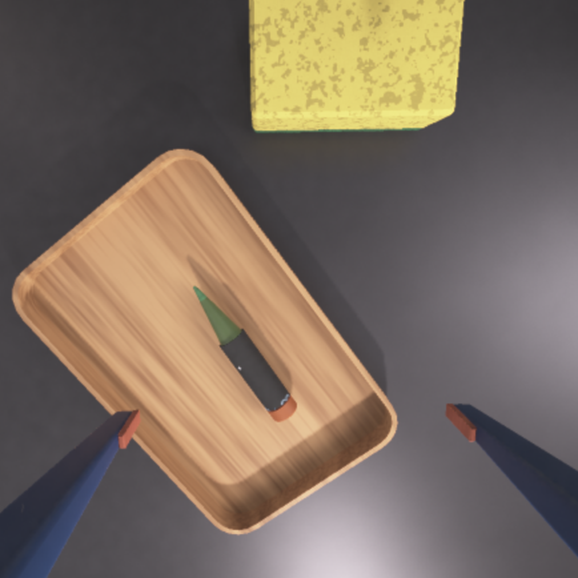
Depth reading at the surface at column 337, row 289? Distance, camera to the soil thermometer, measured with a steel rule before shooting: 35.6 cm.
24.5 cm.
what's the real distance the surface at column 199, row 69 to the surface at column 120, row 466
23.7 cm.
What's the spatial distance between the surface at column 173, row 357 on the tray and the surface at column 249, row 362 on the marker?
4.8 cm.
